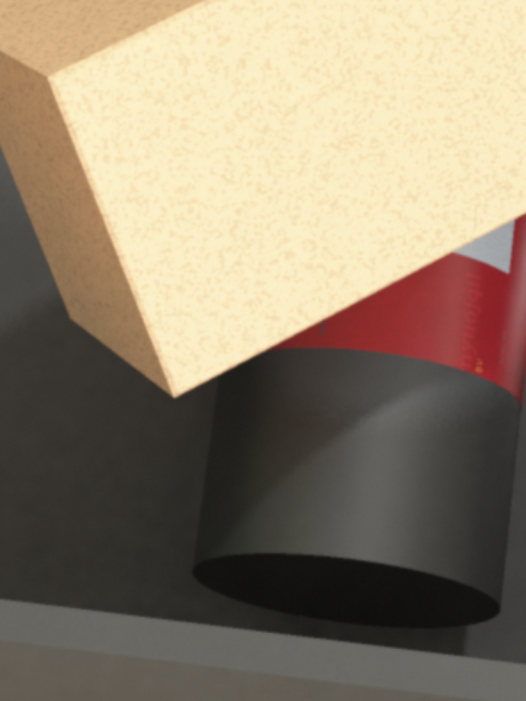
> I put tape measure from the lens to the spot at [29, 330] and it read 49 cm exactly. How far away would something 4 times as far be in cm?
196 centimeters
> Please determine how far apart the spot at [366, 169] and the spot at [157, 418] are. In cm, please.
Around 9.3 centimeters
